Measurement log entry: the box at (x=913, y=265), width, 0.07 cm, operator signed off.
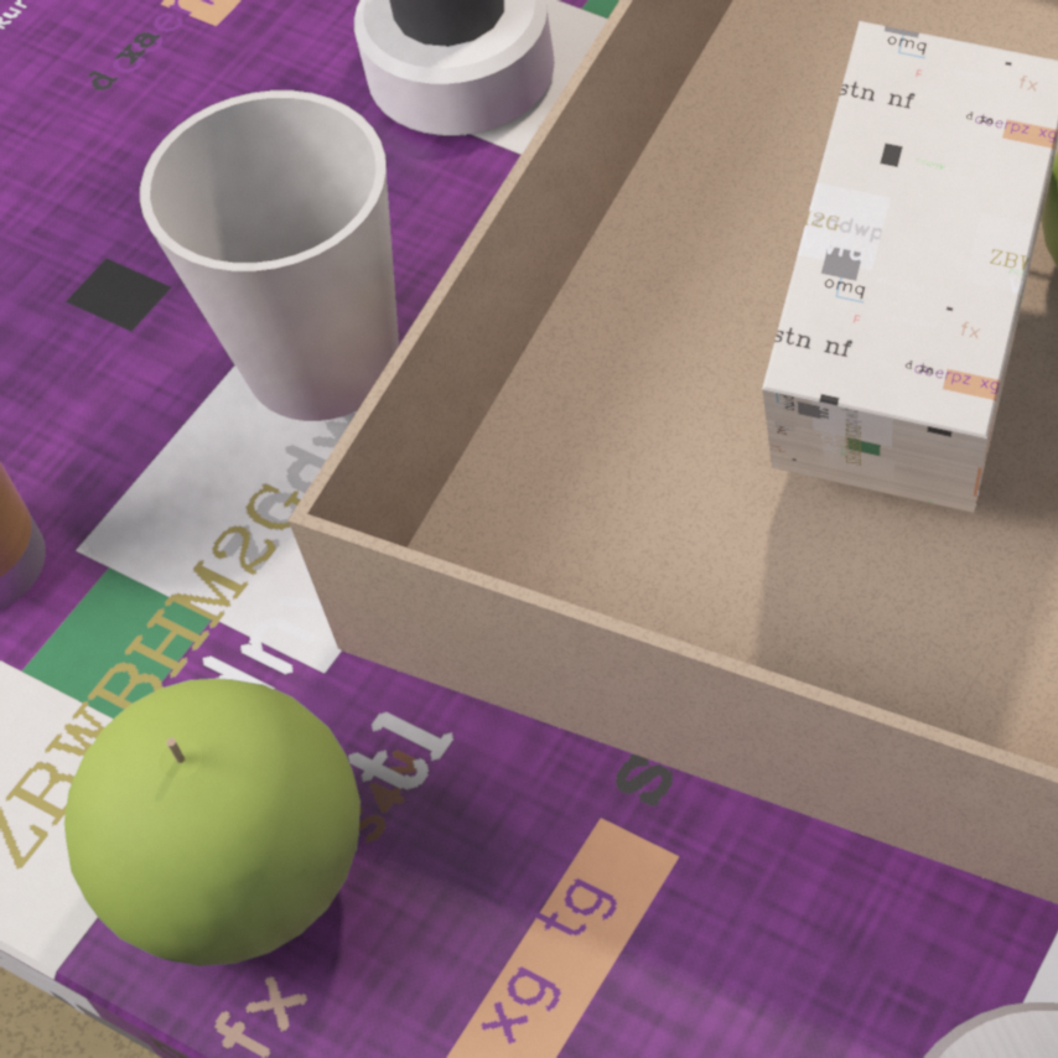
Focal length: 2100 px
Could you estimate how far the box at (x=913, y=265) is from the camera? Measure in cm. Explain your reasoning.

0.07 cm can't be right, so I'll go by the picture.
Real span ≈ 6.9 cm
Edges: (803, 238), (1024, 289)
Apparent span = √((1024 − 803)² + (289 − 238)²) = 227 px
Distance from the camera = focal length × real span ÷ apparent span = 2100 × 6.9 ÷ 227 = 63.8 cm
